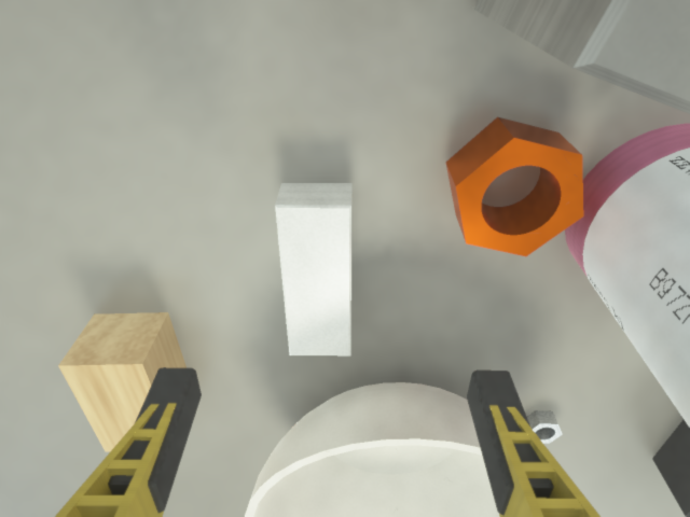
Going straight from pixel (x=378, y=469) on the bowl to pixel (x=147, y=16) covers 0.2 meters.
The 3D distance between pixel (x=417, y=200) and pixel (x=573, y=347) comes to 0.09 meters.
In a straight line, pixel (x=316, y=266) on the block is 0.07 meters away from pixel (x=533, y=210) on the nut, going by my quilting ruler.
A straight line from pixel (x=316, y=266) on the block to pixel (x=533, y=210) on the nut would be 0.07 meters long.
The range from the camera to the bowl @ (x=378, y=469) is 0.23 meters.
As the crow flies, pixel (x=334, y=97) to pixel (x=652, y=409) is 0.2 meters.
